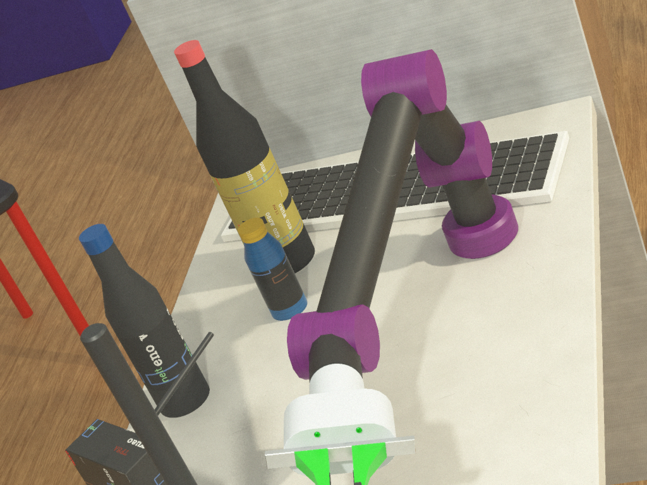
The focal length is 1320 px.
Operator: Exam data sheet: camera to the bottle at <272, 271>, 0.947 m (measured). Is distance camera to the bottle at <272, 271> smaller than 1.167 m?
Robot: yes
